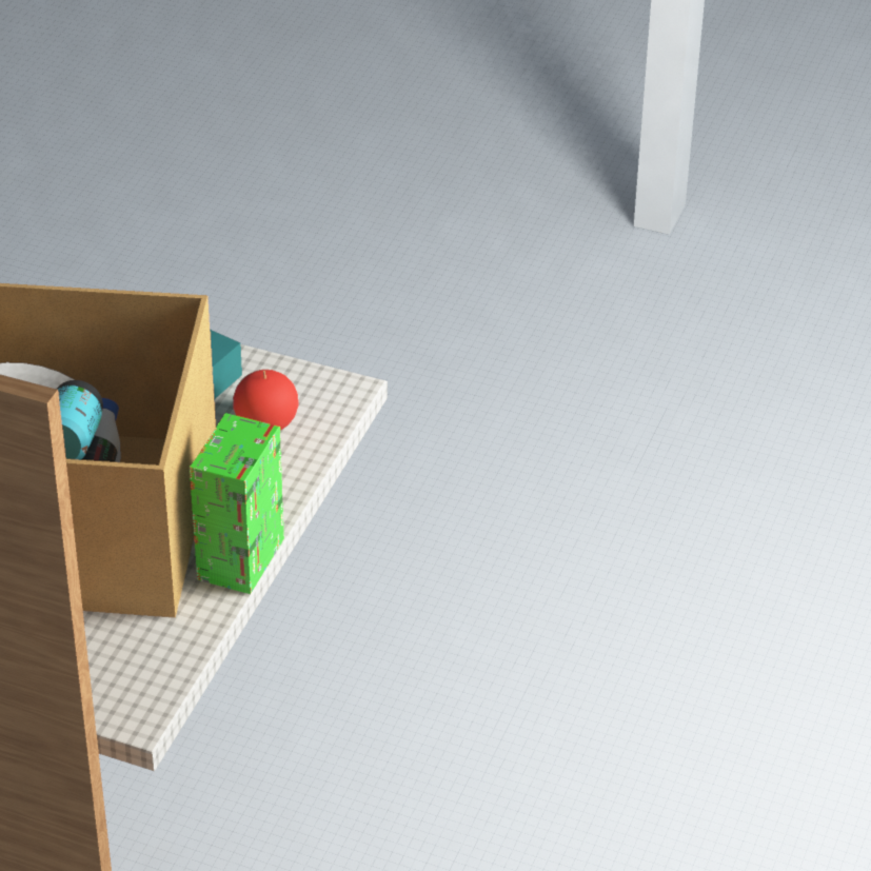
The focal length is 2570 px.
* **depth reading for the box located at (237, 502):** 9.1 ft
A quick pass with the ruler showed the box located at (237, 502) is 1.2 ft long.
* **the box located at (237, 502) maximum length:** 1.2 ft
